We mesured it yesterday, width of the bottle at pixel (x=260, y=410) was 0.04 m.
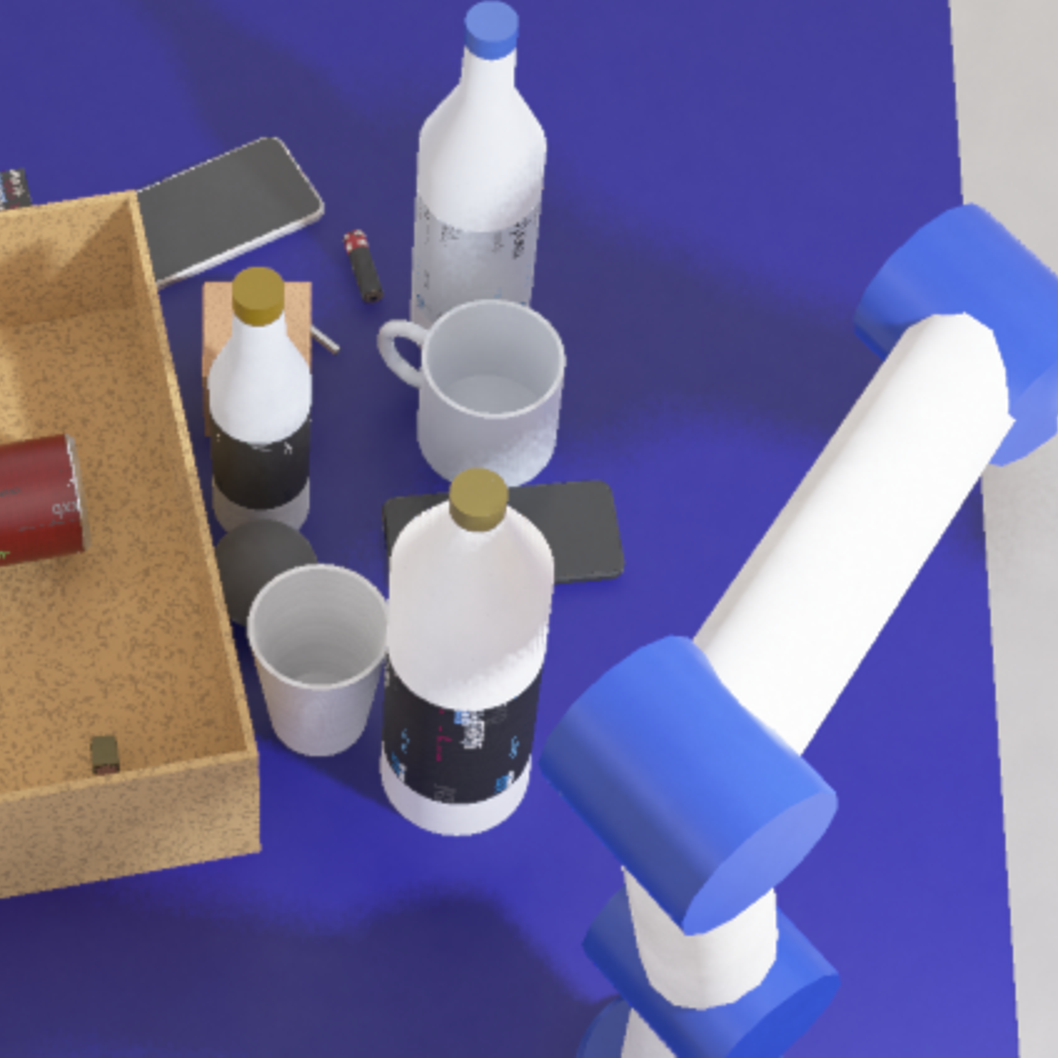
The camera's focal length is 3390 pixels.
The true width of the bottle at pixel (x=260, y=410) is 0.04 m.
